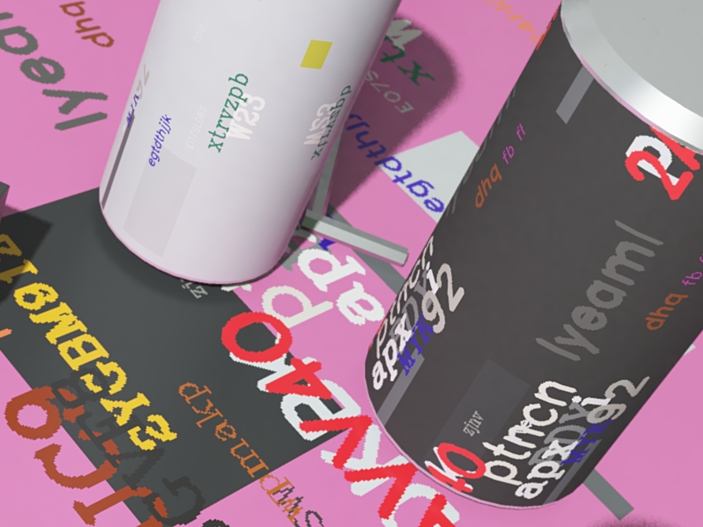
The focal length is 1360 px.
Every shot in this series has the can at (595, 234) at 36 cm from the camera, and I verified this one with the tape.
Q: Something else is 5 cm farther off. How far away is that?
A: 41 cm.
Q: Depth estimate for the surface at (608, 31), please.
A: 35.2 cm.
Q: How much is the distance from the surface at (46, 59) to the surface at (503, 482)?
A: 23.8 cm.
